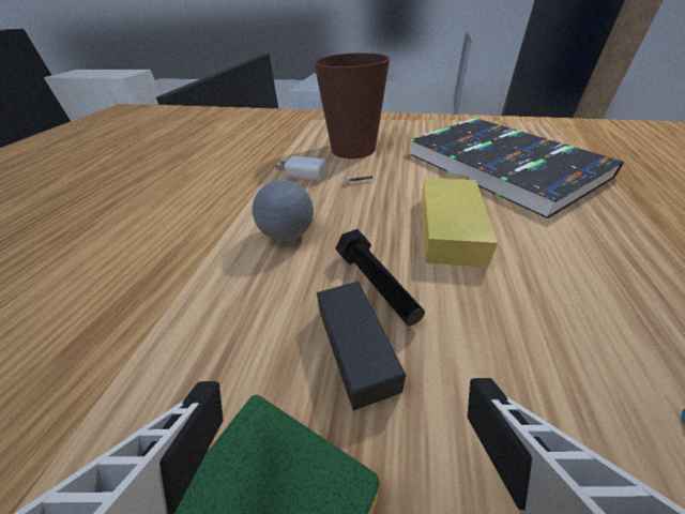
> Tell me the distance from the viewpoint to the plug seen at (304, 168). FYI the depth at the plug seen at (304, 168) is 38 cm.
38 cm
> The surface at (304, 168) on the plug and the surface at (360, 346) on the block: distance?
26.5 cm
